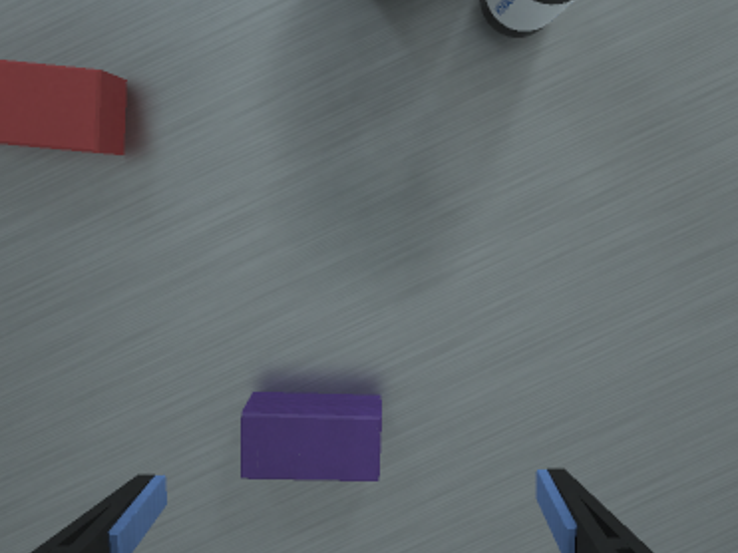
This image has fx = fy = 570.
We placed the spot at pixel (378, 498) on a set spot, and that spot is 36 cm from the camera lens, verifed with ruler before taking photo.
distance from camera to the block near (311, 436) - 31.8 cm
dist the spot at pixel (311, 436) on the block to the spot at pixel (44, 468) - 16.8 cm
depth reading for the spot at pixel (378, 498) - 36 cm
